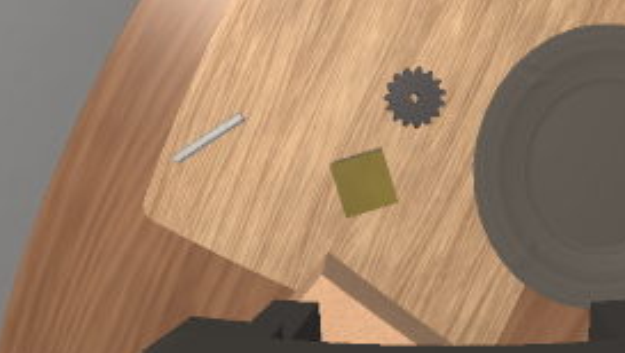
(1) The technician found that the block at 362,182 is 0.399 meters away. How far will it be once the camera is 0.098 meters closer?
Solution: 0.301 meters.
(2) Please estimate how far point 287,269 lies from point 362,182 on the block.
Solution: 0.107 meters.
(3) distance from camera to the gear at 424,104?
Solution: 0.407 meters.
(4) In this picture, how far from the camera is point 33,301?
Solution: 0.483 meters.
